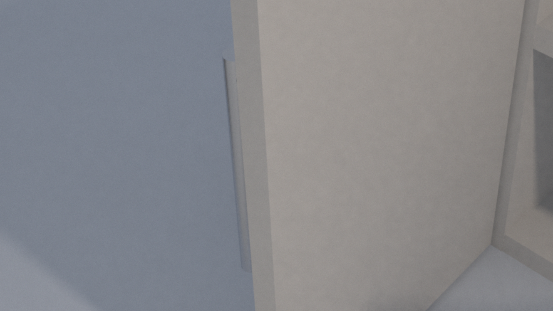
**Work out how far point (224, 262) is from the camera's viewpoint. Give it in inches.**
The distance between the lens and point (224, 262) is 27.9 inches.

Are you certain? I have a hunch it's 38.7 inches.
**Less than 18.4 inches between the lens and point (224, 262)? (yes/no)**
No.

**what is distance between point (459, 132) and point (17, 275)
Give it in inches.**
Between point (459, 132) and point (17, 275), the distance is 12.1 inches.

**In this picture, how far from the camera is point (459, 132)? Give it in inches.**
The camera is separated from point (459, 132) by 23.2 inches.

